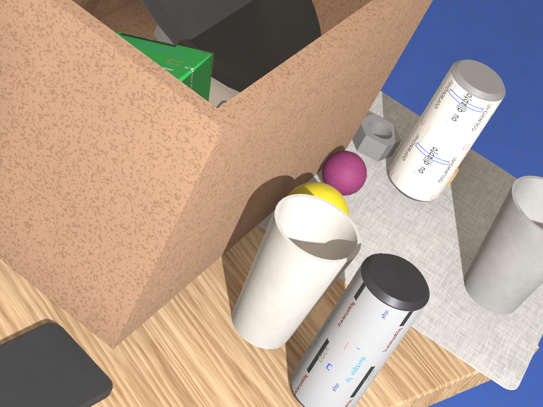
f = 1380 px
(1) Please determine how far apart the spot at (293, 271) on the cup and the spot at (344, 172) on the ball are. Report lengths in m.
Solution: ~0.228 meters.
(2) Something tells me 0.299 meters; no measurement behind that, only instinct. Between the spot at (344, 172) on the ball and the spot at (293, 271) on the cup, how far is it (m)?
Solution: ~0.228 meters.
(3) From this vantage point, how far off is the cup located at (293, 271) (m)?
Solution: ~0.996 meters.
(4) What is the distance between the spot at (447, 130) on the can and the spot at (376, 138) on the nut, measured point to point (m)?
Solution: ~0.088 meters.
